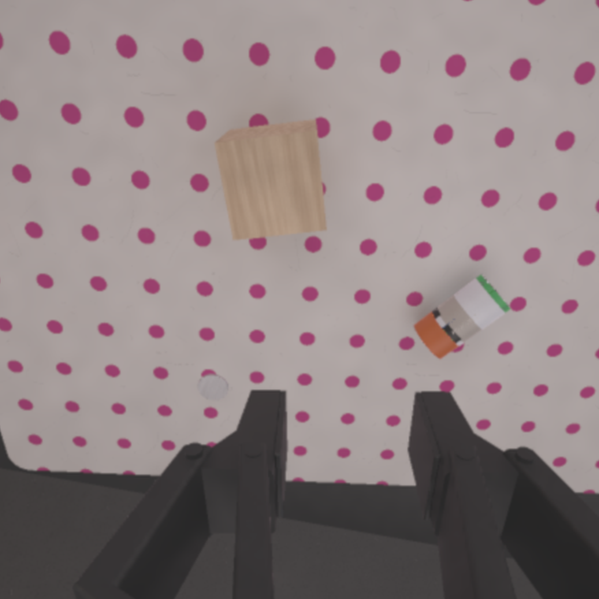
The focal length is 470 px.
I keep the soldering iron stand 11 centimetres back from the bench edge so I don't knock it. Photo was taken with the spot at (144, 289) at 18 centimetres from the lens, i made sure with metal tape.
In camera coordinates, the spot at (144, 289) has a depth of 18 centimetres.
